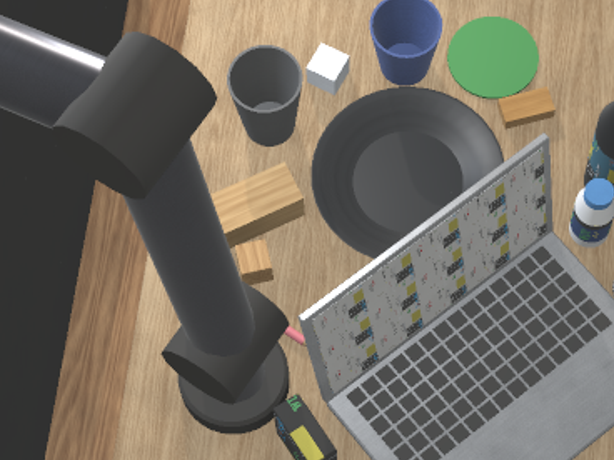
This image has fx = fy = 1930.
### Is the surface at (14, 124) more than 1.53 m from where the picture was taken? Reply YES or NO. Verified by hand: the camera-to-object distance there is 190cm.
YES

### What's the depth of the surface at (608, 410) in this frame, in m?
1.54 m

